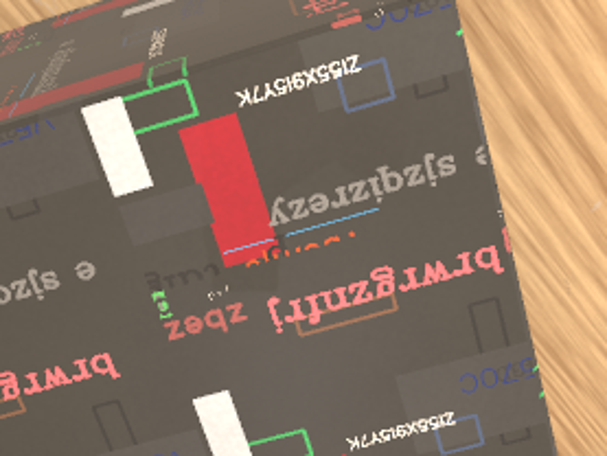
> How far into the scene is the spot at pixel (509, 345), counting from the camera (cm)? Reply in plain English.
The camera depth at the spot at pixel (509, 345) is 14.1 centimetres.
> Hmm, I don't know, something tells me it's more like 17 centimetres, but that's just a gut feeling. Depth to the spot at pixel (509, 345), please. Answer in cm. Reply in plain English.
The camera depth at the spot at pixel (509, 345) is 14.1 centimetres.
